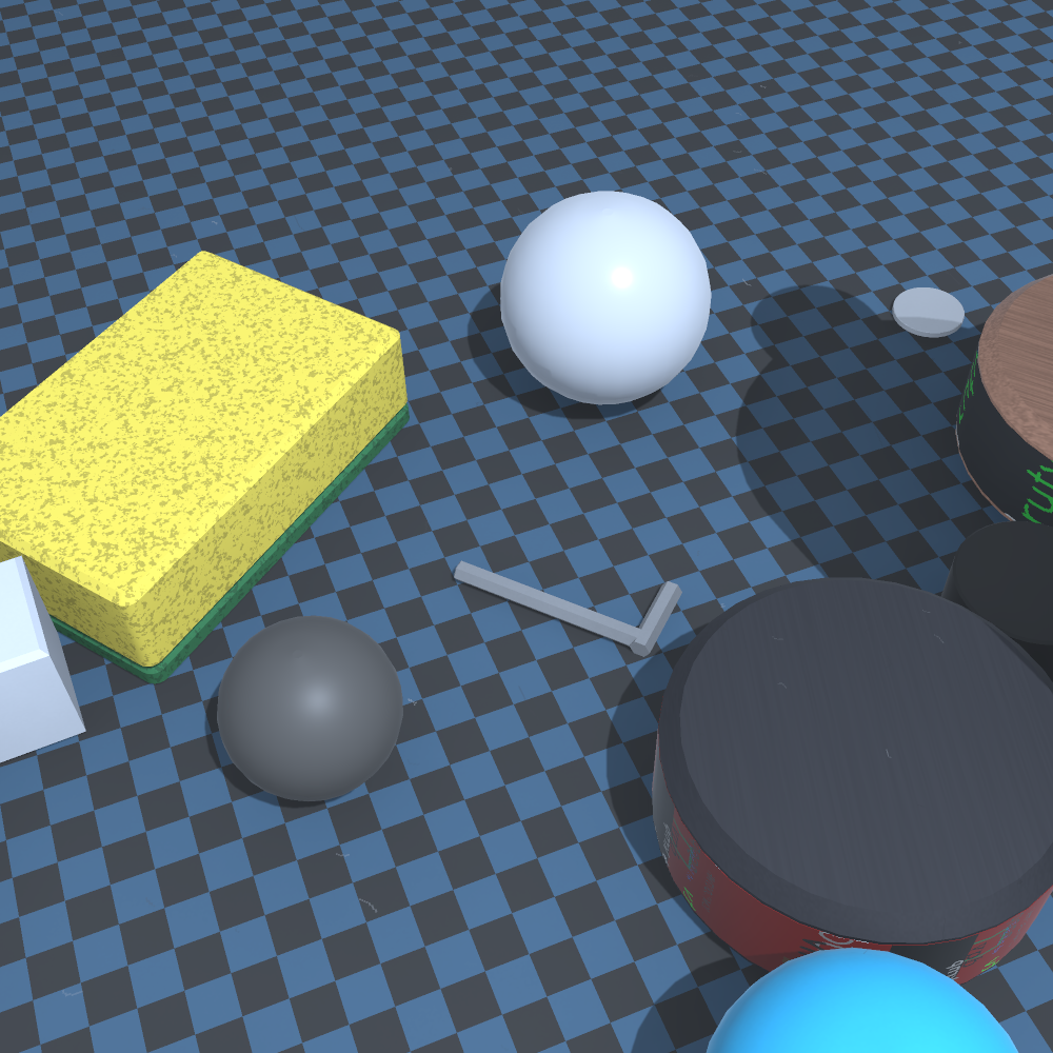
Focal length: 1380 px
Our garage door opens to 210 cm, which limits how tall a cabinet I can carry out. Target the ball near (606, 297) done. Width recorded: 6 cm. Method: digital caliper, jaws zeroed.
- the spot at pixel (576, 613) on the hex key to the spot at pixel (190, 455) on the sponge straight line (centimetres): 11
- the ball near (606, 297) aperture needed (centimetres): 6
